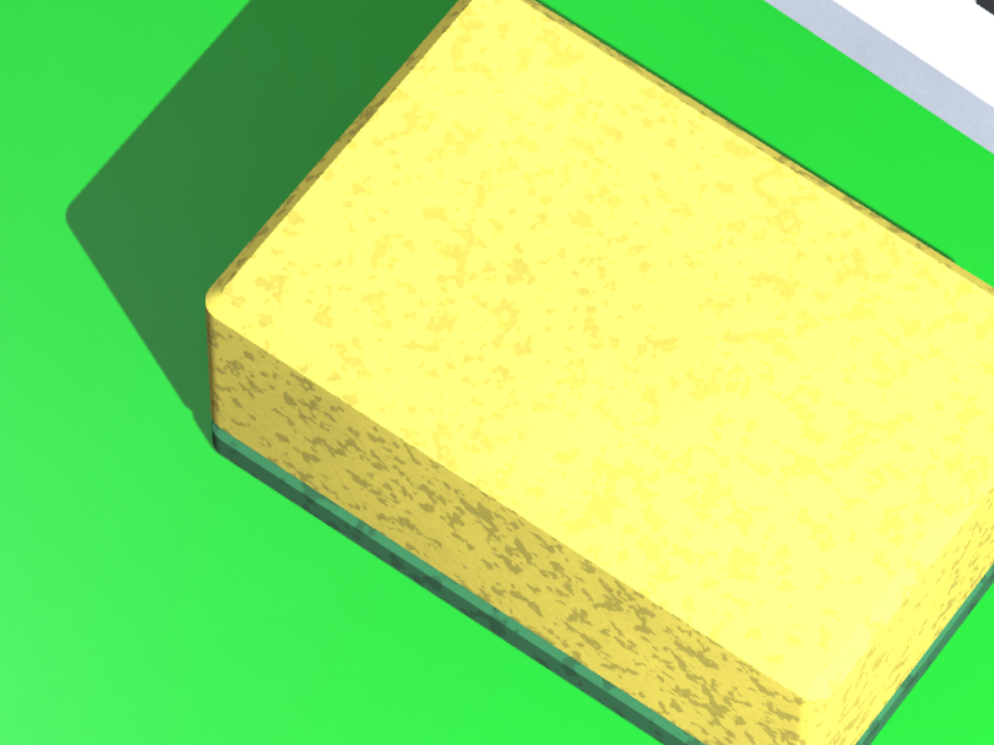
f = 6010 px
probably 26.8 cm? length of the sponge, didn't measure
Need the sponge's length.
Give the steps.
Distance: about 69.4 cm
Endpoints: (308, 175), (972, 608)
Apparent span = sqrt((972 - 308)^2 + (608 - 175)^2) = 793 px
Actual span = distance * apparent span / focal length = 69.4 * 793 / 6010 = 9.2 cm
